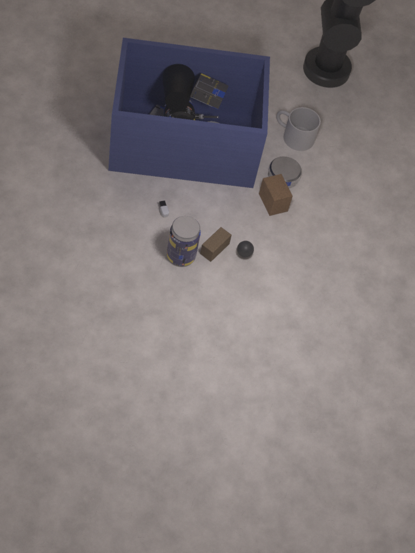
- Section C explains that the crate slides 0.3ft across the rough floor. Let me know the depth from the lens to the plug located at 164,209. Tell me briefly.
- Somewhere near 8.4ft.
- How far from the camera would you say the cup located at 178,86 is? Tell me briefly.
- I'd say 8.5ft.
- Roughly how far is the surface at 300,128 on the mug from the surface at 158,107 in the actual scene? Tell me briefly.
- Straight line: 1.3ft.
